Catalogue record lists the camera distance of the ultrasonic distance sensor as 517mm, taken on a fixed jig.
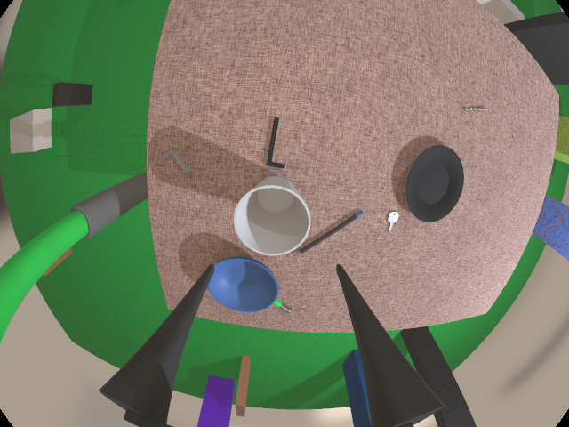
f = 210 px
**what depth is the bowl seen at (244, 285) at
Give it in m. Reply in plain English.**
I'd estimate 0.419m.

